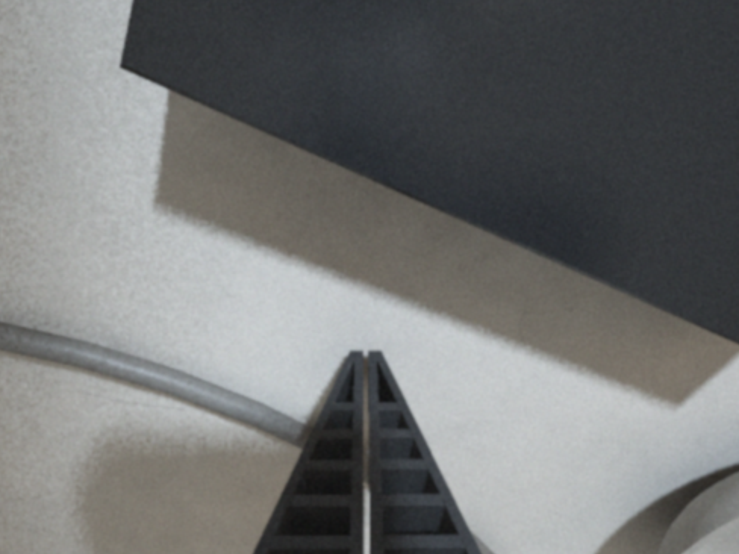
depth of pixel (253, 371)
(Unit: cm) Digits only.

11.2

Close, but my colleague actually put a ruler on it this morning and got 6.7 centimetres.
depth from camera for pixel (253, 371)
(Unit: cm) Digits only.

6.7

